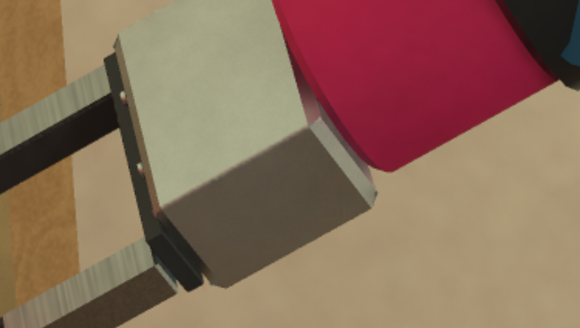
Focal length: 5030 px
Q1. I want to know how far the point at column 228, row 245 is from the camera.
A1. The z-distance from the camera to the point at column 228, row 245 is 1.44 m.

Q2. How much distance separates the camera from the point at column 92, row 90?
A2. The scene depth at the point at column 92, row 90 is 1.5 m.

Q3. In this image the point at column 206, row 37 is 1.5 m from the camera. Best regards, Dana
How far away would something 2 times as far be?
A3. That comes to 3 m.

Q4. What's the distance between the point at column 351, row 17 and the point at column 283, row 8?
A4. The vector from the point at column 351, row 17 to the point at column 283, row 8 has a length of 0.02 m.

